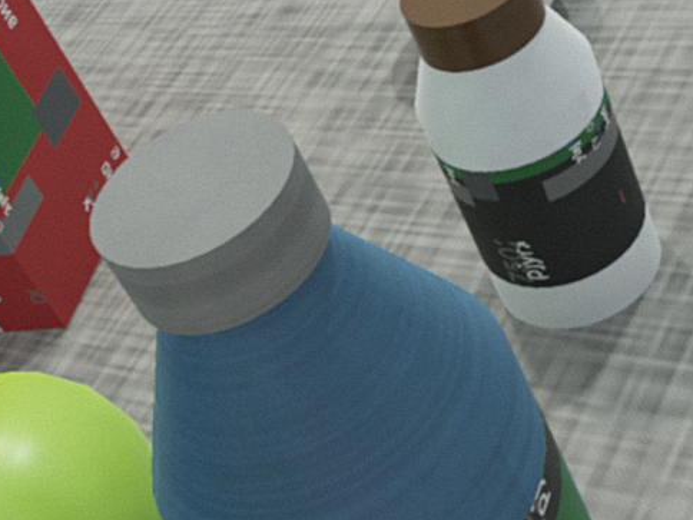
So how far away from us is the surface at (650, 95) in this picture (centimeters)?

43.2 centimeters

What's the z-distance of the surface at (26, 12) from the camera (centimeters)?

45 centimeters

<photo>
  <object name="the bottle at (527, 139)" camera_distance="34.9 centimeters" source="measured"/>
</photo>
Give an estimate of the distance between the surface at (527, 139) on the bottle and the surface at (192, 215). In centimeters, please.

16 centimeters

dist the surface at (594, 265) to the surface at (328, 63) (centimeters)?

17 centimeters

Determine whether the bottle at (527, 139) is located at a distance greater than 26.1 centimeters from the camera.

yes

